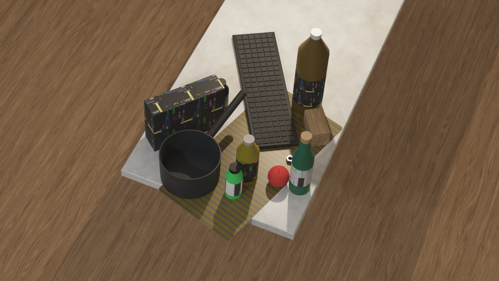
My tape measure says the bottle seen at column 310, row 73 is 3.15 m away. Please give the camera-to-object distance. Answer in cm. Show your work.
Depth ≈ 315.0 cm (from the question)
So the depth is 315.0 cm.
